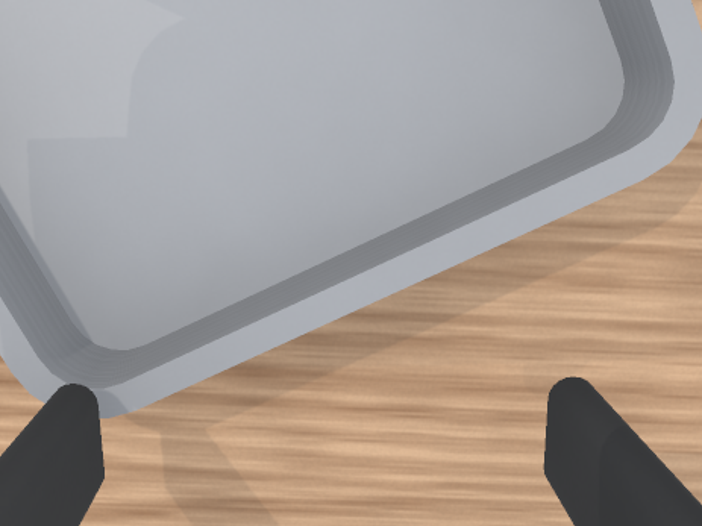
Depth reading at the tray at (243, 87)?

~120 mm

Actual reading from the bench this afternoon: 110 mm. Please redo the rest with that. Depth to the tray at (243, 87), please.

110 mm

